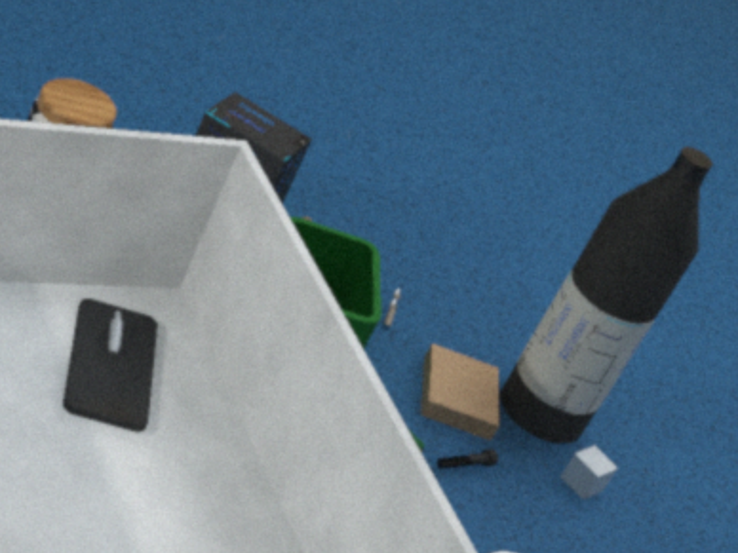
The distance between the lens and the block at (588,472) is 1.6 meters.
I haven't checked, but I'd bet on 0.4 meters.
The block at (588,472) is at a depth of 1.6 meters.
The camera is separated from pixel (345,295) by 1.7 meters.
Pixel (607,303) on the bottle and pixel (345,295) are 0.3 meters apart.
